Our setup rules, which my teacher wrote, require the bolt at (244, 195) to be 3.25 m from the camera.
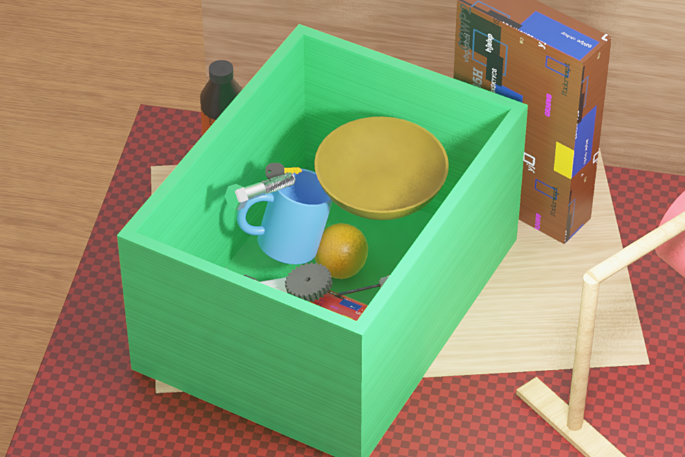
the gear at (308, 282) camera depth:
2.48 m
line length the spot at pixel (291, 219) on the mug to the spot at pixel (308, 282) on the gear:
0.08 m
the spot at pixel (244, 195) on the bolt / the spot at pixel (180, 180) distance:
0.08 m
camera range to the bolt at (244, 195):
2.45 m
